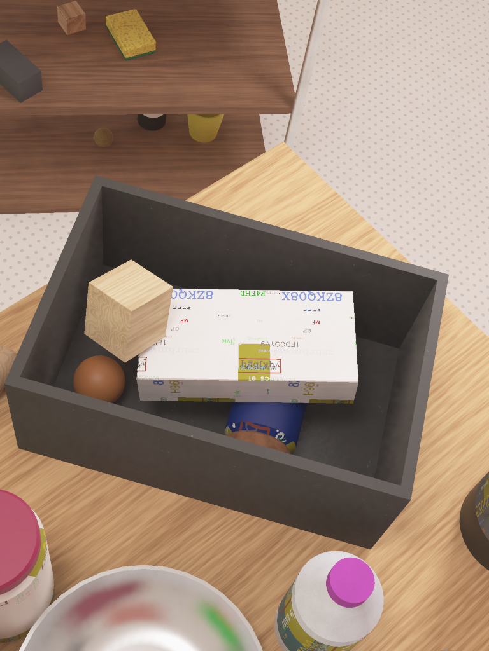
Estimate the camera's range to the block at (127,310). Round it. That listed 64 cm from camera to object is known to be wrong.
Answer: 68 cm
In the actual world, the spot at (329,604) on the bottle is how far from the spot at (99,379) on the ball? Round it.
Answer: 26 cm
